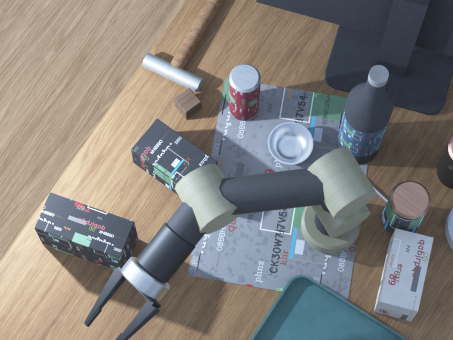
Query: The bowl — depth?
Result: 2.1 m
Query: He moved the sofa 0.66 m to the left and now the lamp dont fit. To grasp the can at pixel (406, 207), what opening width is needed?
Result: 0.06 m
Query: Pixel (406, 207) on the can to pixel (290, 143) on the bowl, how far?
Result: 0.26 m
